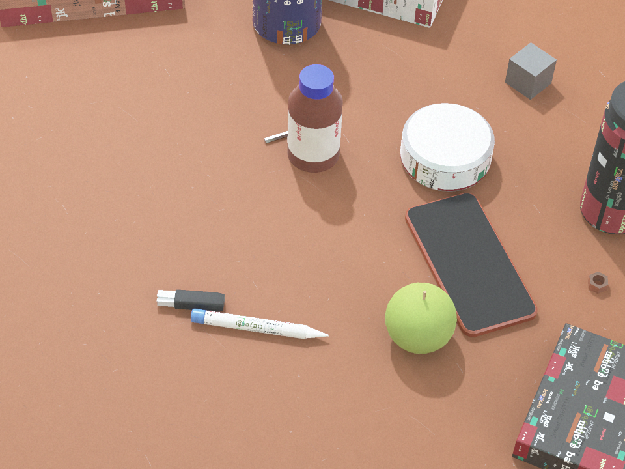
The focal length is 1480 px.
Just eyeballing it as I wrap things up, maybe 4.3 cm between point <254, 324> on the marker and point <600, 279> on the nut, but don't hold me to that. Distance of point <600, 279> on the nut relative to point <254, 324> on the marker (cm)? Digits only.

30.8

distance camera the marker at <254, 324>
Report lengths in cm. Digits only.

125.2

